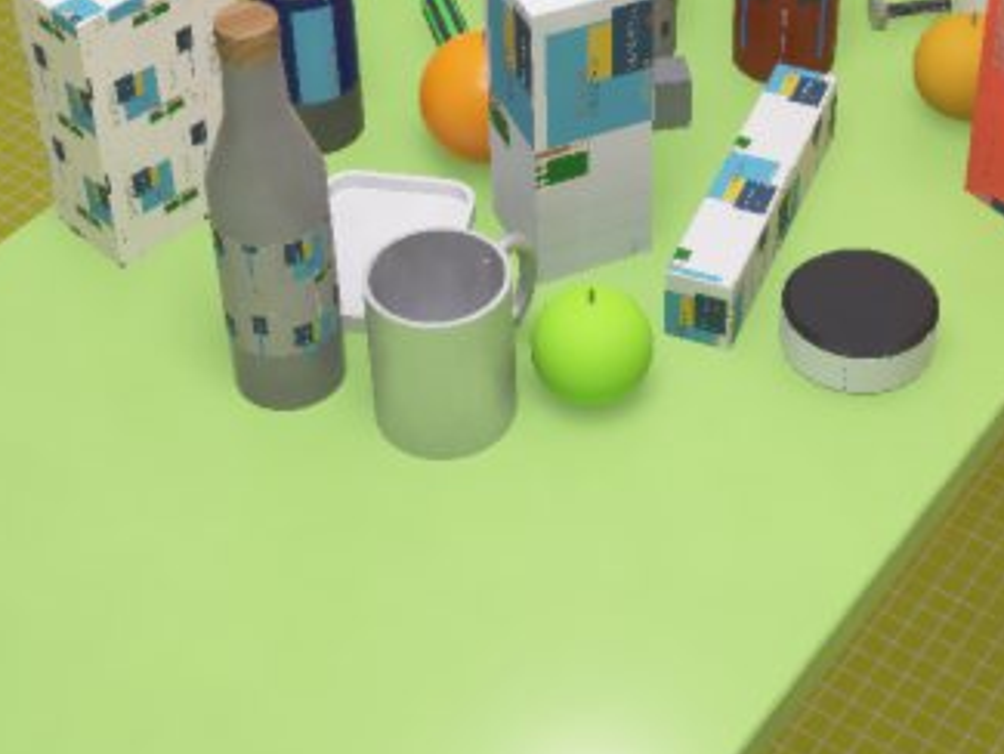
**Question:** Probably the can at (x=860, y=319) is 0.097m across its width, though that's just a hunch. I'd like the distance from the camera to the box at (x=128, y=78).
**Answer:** 1.162m

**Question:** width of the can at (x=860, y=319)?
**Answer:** 0.083m

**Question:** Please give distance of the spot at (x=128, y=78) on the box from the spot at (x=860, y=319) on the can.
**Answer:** 0.41m

